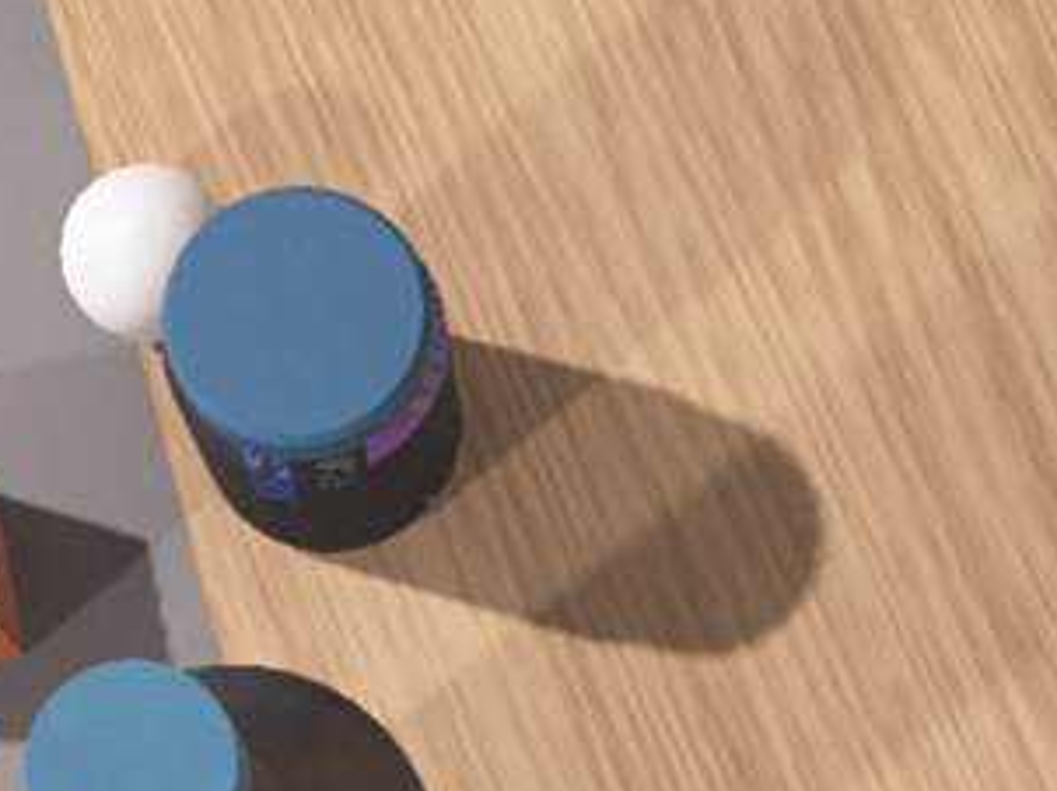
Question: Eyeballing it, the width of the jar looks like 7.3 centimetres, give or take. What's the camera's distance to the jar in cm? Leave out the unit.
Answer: 63.7

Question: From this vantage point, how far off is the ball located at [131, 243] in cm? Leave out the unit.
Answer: 69.6

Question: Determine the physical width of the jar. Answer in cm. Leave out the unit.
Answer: 6.4

